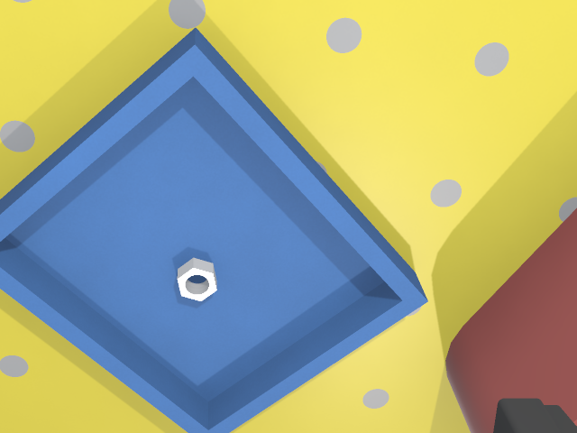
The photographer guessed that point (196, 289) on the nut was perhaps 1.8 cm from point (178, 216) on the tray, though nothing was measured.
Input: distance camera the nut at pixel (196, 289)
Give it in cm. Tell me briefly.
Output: Roughly 26 centimeters.
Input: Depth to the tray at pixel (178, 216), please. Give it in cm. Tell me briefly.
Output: 24.8 centimeters or so.
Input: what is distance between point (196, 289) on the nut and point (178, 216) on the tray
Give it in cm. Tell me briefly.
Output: About 2.9 centimeters.
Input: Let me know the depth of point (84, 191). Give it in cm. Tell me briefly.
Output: The depth is 24 centimeters.
